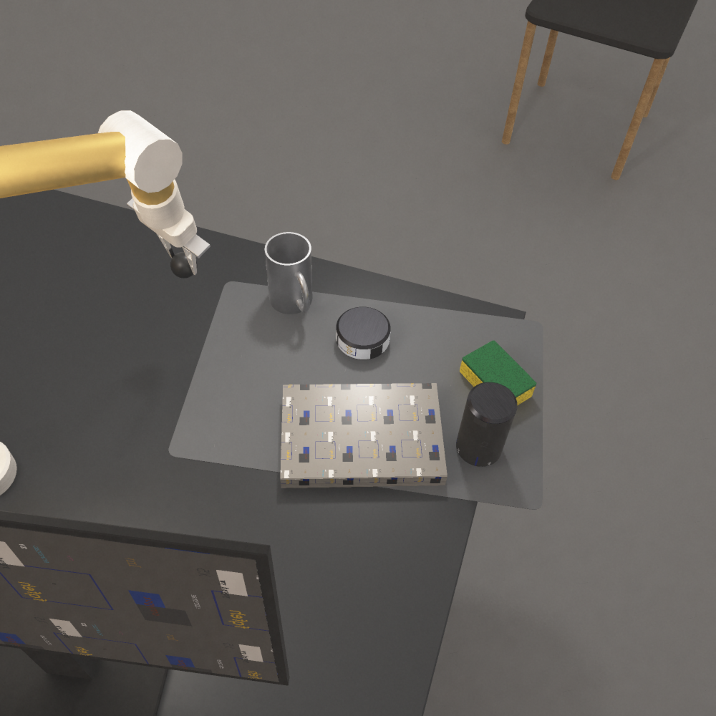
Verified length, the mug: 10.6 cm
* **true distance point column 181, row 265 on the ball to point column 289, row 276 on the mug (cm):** 13.9
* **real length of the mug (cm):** 10.6
